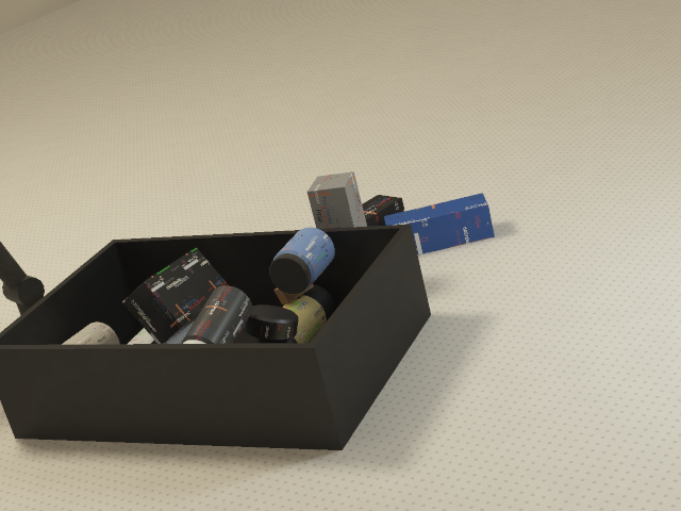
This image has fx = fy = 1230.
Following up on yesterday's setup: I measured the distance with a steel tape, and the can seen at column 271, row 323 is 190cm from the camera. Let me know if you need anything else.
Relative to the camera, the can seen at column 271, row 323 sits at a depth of 190cm.
